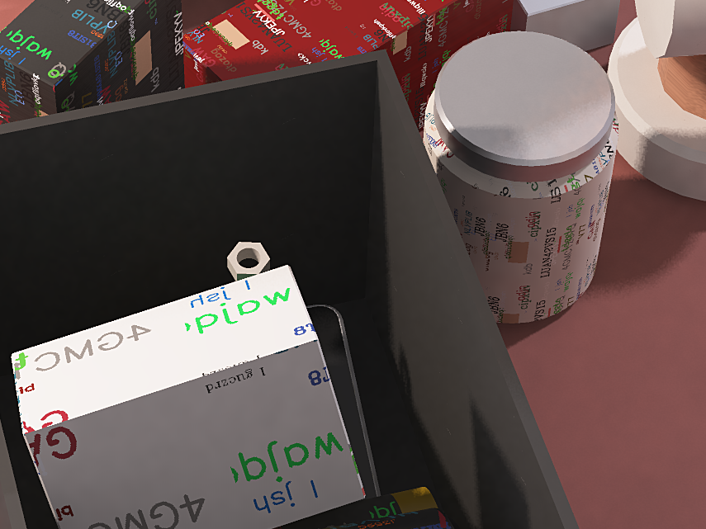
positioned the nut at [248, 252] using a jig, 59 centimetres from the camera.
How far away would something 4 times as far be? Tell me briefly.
That would be 236 centimetres.

